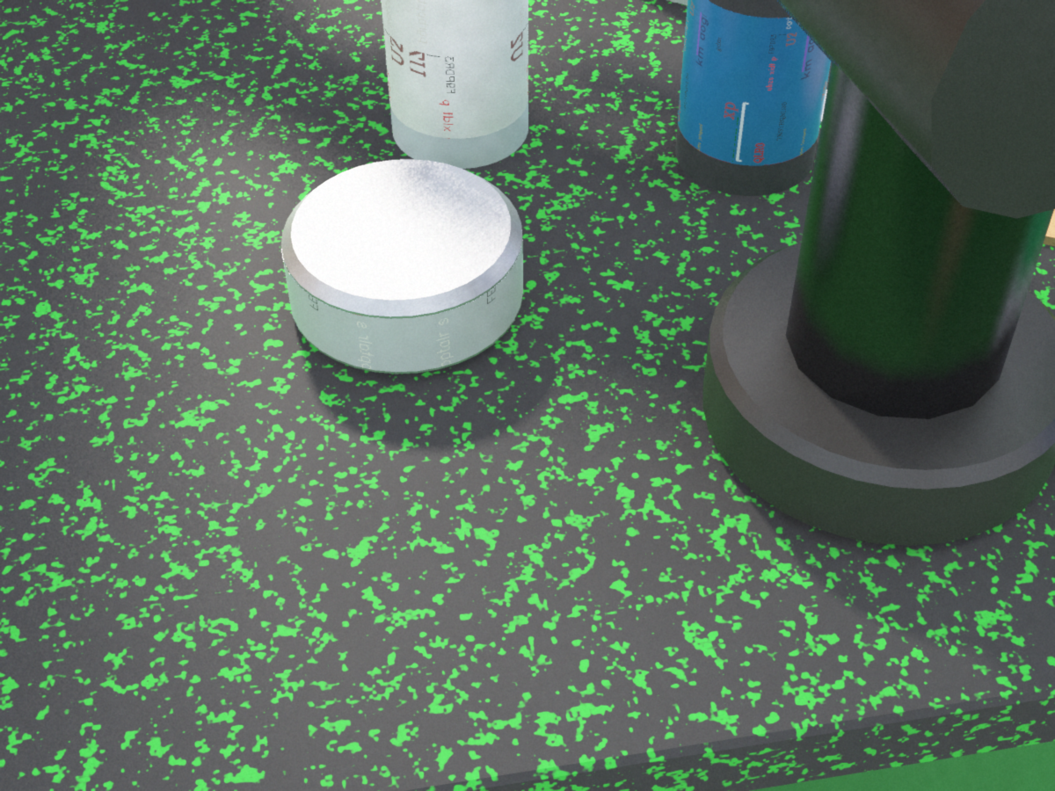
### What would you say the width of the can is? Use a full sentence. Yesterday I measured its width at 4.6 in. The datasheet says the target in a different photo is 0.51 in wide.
The true width of the can is 4.6 in.

